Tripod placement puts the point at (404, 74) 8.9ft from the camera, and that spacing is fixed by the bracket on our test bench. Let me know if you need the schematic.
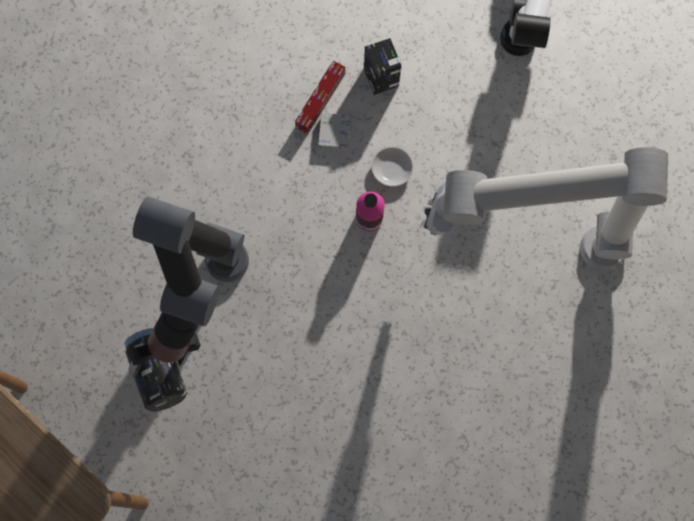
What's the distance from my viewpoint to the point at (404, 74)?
8.9ft.

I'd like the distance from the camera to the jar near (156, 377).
7.1ft.

